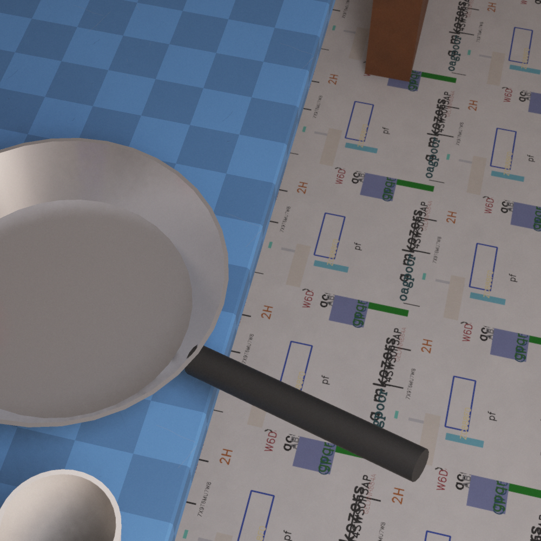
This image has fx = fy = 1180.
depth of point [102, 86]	98 centimeters
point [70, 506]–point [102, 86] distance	40 centimeters
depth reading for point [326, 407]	75 centimeters
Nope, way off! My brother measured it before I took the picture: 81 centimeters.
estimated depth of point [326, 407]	81 centimeters
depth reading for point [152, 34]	110 centimeters
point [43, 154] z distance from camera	96 centimeters
